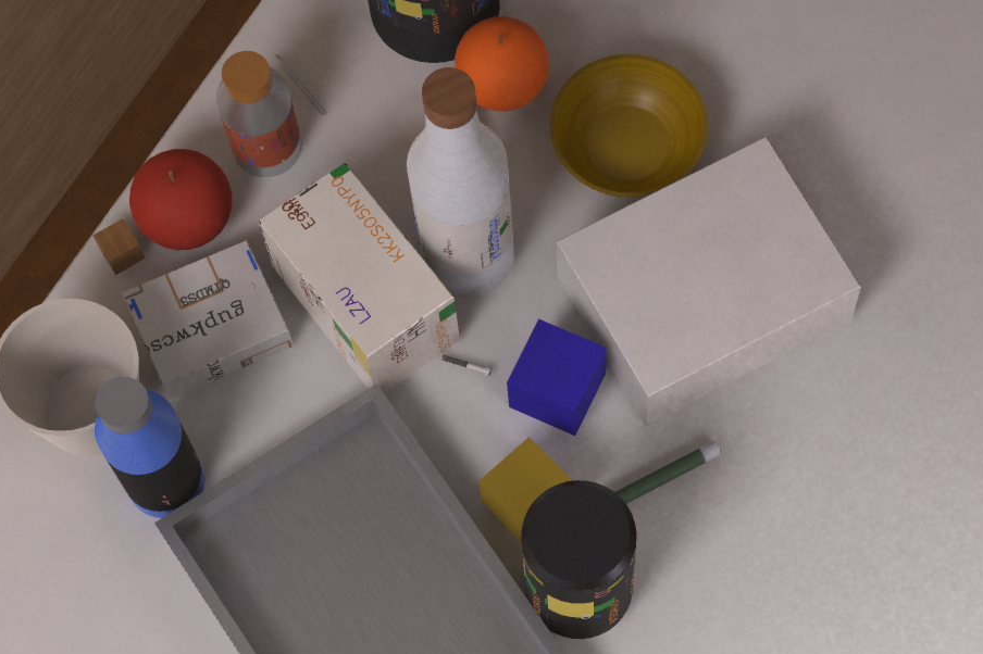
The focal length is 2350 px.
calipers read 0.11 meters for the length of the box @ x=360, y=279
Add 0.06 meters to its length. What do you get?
0.17 meters.
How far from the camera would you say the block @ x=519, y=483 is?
1.19 meters.
